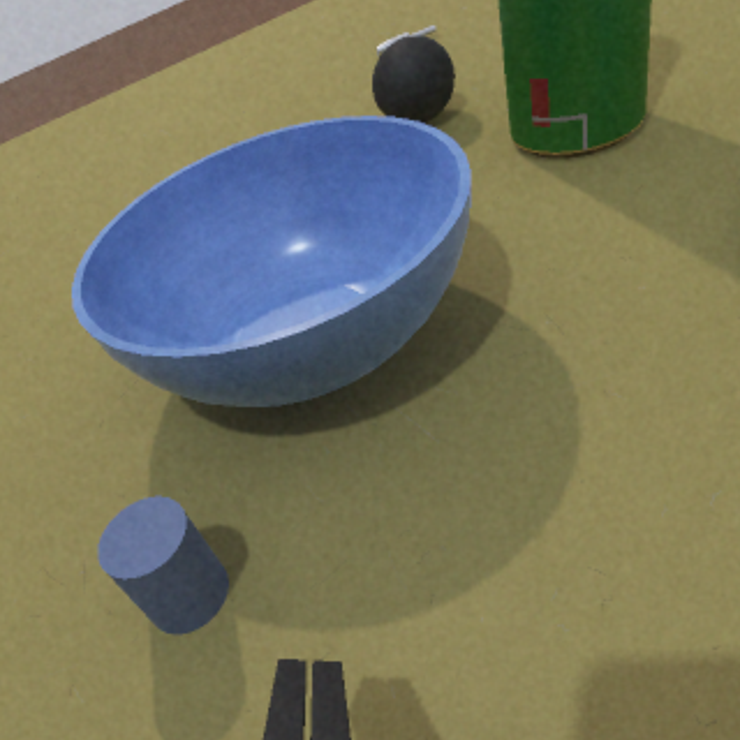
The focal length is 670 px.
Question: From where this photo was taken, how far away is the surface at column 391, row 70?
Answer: 31.8 cm.

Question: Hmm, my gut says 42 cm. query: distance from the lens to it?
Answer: 31.8 cm.

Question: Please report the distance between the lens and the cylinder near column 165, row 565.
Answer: 14.7 cm.

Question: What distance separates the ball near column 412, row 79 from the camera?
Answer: 31.6 cm.

